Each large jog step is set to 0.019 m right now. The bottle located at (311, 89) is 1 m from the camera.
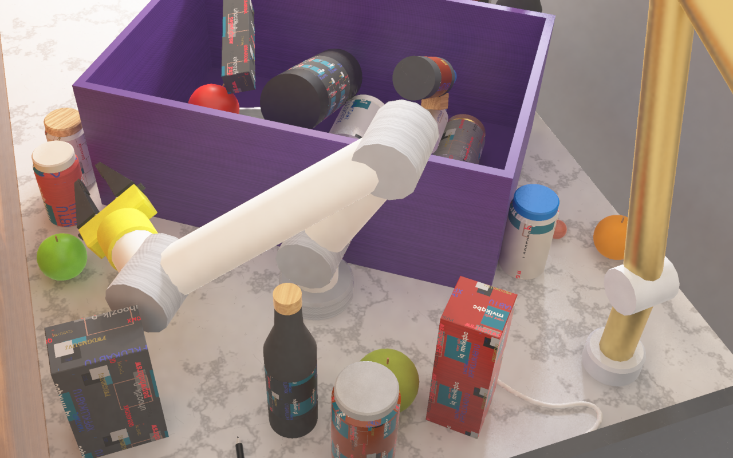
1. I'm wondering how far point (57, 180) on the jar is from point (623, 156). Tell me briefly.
It comes to 0.796 m.
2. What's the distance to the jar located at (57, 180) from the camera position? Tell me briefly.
Depth: 1.03 m.
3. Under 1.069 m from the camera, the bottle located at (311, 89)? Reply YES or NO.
YES
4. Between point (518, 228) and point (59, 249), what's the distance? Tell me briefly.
0.528 m
